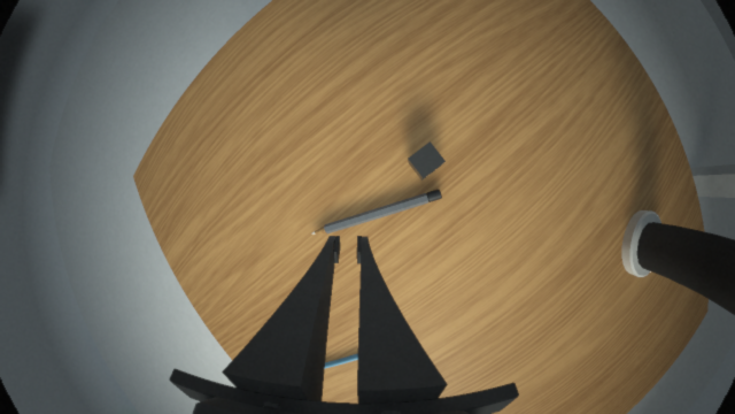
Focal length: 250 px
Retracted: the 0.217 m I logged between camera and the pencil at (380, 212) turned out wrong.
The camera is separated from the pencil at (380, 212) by 0.249 m.
